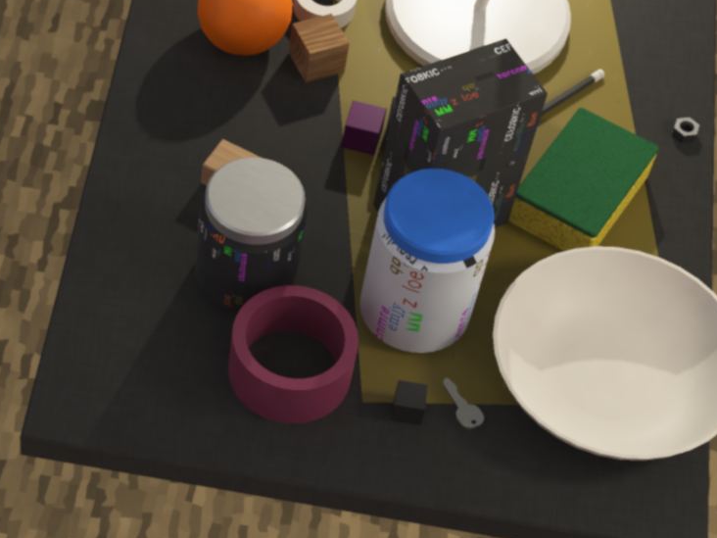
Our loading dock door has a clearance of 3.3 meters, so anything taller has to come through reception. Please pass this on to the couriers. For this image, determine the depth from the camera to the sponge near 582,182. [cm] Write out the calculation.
Actual size ≈ 7.9 cm
Opposite edges: (543, 155), (621, 211)
Size in pixels = sqrt((621 - 543)^2 + (211 - 155)^2) = 96 px
Focal length ≈ 1880 px
Distance = focal length * actual size / size in pixels = 1880 * 7.9 / 96 = 154.7 cm
